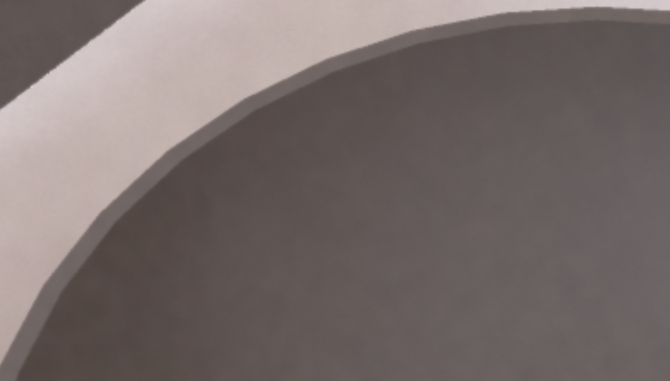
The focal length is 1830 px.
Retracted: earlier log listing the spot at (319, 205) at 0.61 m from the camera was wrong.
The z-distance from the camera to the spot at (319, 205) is 0.289 m.
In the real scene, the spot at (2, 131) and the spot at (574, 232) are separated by 0.112 m, point to point.
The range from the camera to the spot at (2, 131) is 0.342 m.
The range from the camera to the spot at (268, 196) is 0.284 m.
